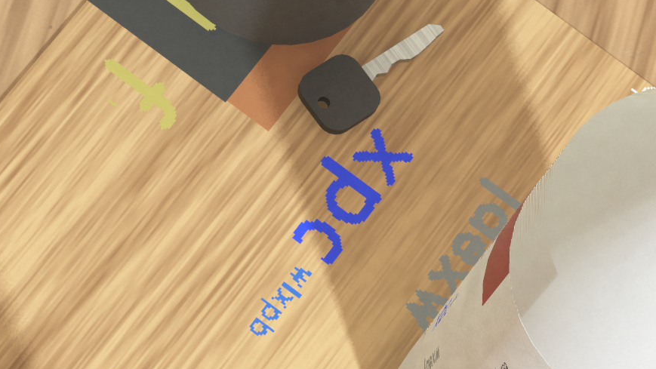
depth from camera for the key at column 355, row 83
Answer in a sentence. The range from the camera to the key at column 355, row 83 is 90.1 cm.
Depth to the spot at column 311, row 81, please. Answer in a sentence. The distance between the lens and the spot at column 311, row 81 is 89.8 cm.
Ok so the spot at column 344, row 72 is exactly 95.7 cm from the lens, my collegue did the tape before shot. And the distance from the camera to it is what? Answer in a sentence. The spot at column 344, row 72 is at a depth of 95.7 cm.
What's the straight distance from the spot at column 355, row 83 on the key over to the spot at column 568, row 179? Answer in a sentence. A string stretched from the spot at column 355, row 83 on the key to the spot at column 568, row 179 would measure 22.7 cm.
